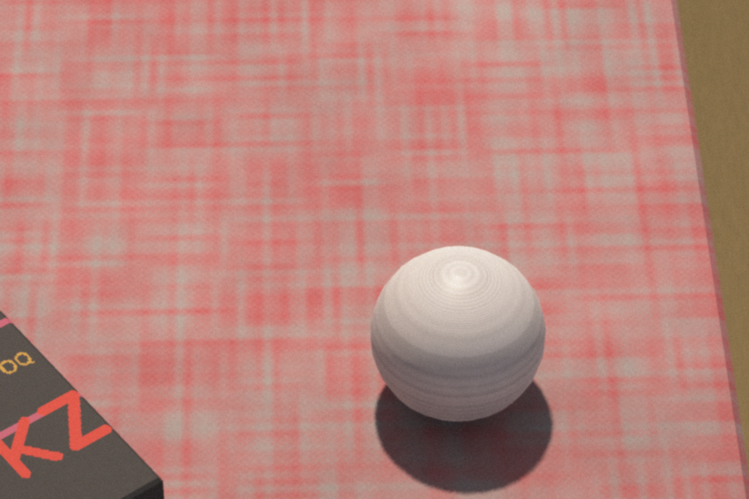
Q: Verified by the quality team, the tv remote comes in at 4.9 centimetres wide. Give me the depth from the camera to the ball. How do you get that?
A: True span ≈ 4.2 cm
Edge pixels: (379, 295), (535, 373)
Span in pixels = sqrt((535 - 379)^2 + (373 - 295)^2) = 174 px
Focal length ≈ 3050 px
Distance = focal length * true span / span in pixels = 3050 * 4.2 / 174 = 73.6 cm
